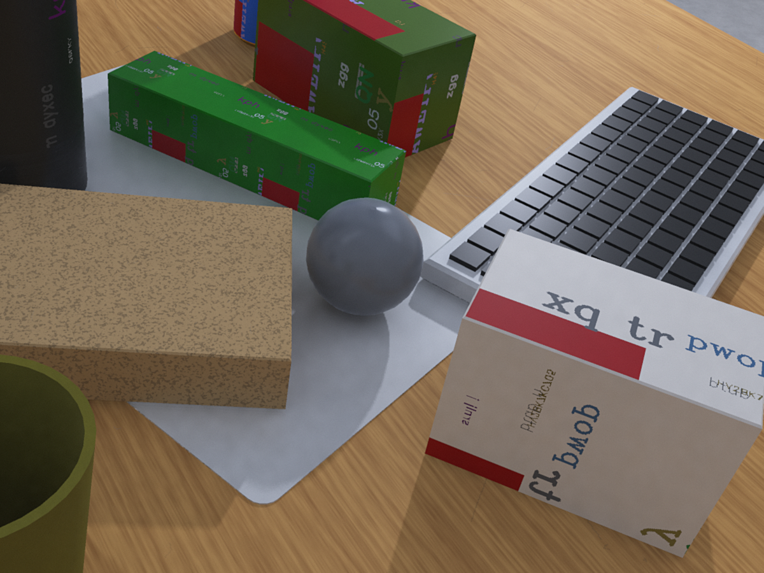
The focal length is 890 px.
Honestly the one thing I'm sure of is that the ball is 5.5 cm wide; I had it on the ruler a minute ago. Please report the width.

5.5 cm wide.

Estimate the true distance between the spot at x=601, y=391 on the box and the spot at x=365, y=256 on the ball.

It comes to 12.9 cm.

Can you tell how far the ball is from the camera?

Depth: 40.6 cm.

